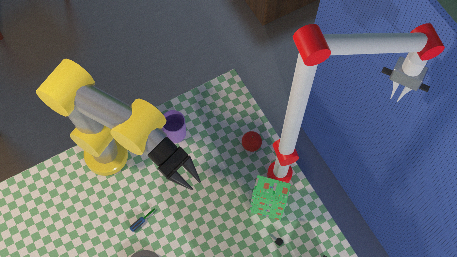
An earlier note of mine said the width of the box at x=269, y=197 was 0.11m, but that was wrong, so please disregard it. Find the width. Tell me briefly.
roughly 0.1m

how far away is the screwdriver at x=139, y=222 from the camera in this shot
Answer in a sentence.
It's about 1.89m away.

